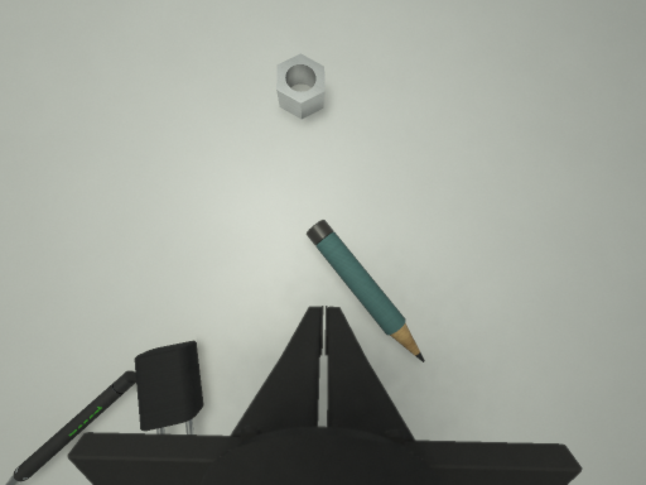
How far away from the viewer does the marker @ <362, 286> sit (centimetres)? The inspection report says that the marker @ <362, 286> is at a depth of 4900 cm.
I think there's been a mix-up: it looks like 17.9 cm, not 4900 cm.

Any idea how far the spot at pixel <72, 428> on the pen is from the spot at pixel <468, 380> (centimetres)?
~28.4 cm

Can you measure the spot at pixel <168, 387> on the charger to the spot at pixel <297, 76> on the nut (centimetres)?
~25.4 cm

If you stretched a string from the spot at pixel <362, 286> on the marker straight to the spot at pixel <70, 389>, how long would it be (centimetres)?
They're about 22.4 cm apart.

